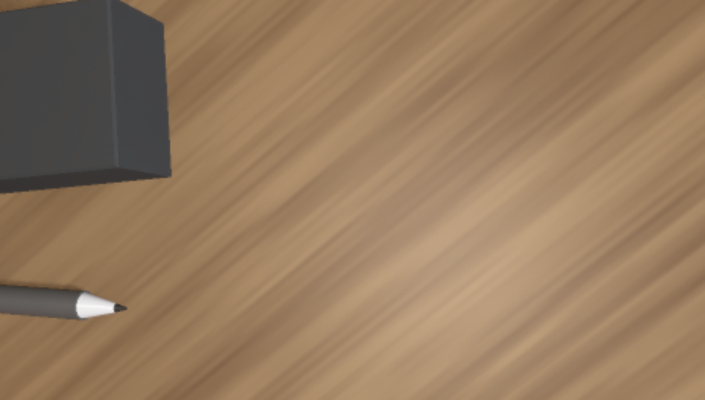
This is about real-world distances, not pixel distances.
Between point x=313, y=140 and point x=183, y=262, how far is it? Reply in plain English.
~58 mm
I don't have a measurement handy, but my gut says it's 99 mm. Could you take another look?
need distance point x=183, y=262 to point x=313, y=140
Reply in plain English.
58 mm or so.
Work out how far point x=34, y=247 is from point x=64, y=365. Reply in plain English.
Close to 41 mm.
